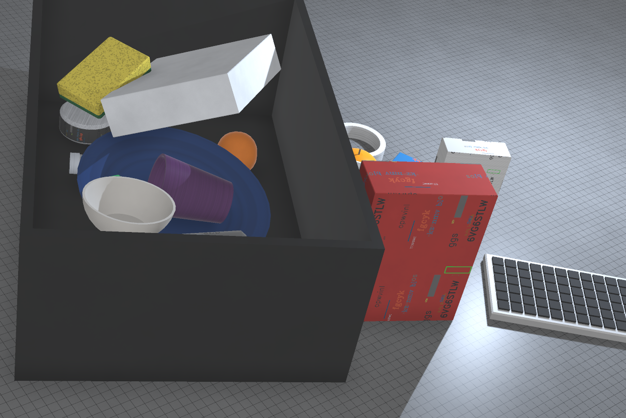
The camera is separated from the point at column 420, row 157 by 1.8 meters.
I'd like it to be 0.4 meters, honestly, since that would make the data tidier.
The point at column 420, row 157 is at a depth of 1.8 meters.
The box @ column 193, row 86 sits 1.4 meters from the camera.
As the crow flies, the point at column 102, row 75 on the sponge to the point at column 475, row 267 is 0.6 meters.
